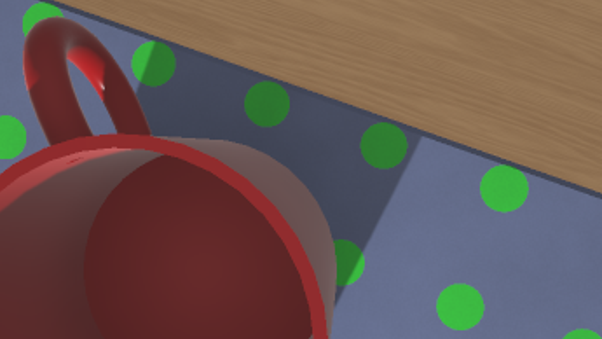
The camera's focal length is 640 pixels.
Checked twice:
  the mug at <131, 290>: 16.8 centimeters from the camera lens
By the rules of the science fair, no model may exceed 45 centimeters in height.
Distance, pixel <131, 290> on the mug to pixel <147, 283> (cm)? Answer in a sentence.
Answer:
It comes to 0.5 centimeters.
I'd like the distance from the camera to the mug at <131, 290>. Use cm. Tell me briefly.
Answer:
16.8 centimeters from the camera.
